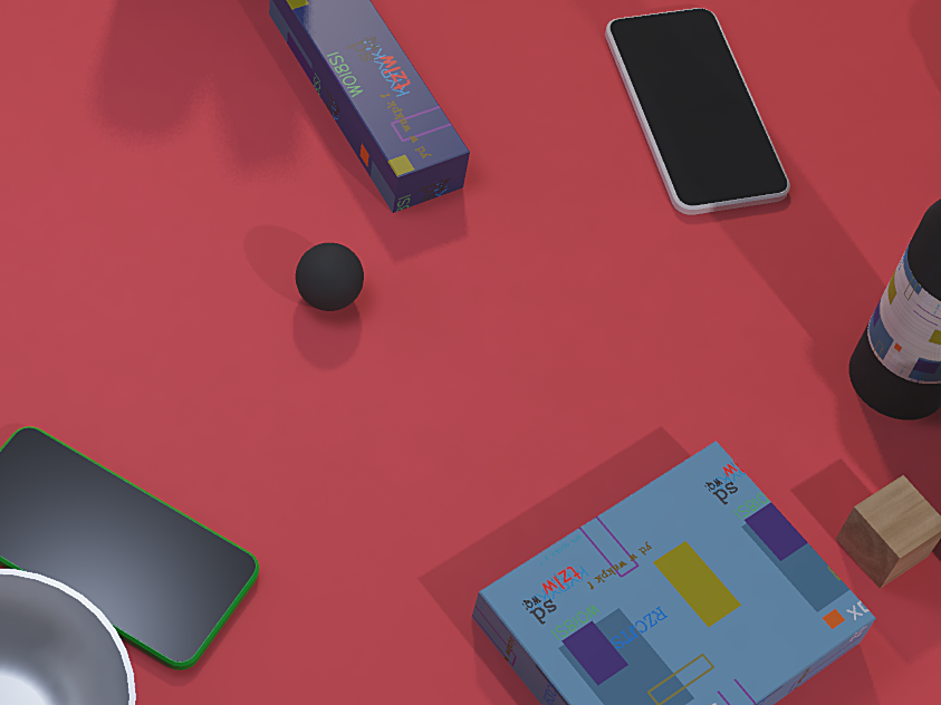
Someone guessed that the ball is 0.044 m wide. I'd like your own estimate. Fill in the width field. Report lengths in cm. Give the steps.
Depth ≈ 114.6 cm
Opposite edges: (296, 276), (363, 276)
Apparent size = 363 − 296 = 67 px
Focal length ≈ 2000 px
Actual size = depth × apparent size / focal length = 114.6 × 67 / 2000 = 3.8 cm
